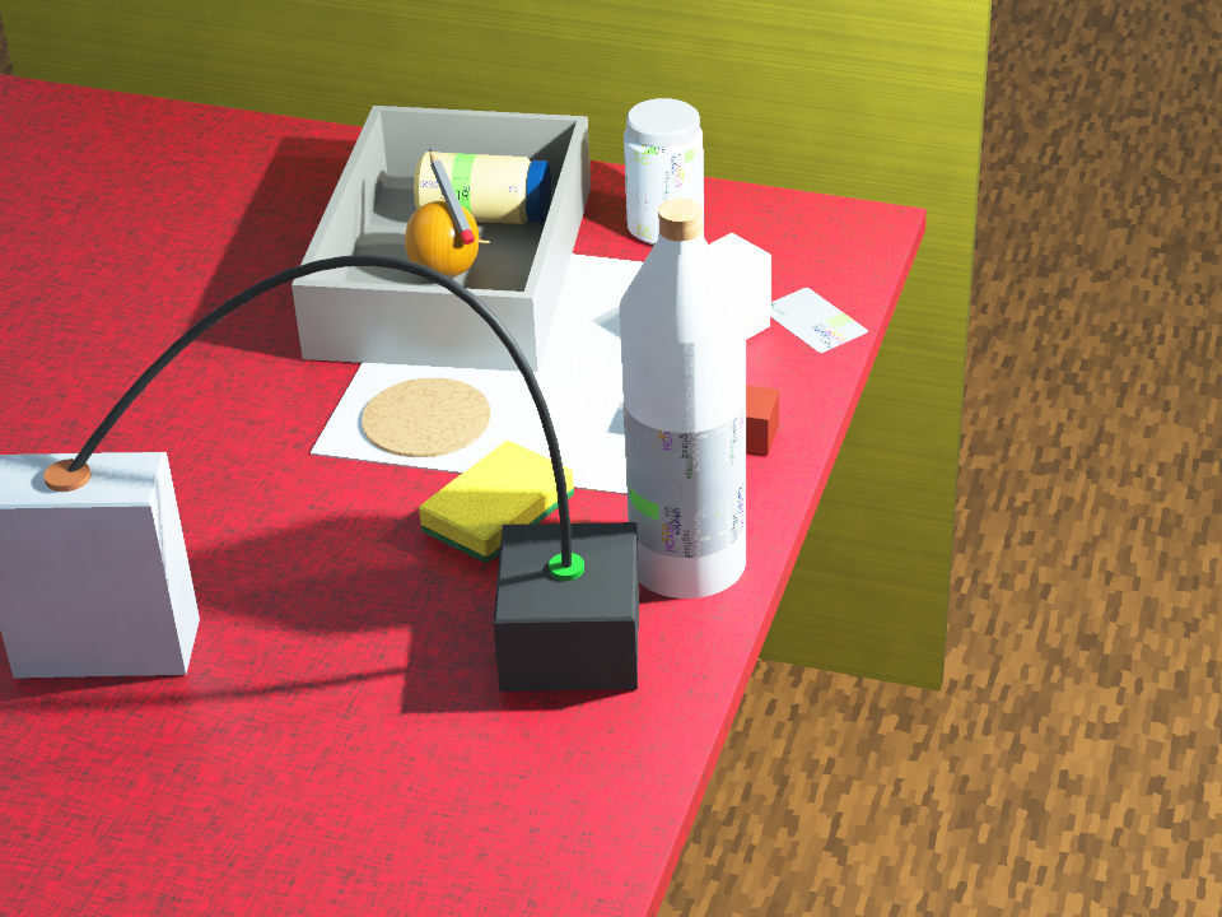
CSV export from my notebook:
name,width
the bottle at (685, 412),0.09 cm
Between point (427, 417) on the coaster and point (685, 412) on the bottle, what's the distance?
0.35 m.
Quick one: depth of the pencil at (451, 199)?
1.98 m.
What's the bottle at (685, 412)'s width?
0.09 cm can't be right. It looks like about 0.09 m.
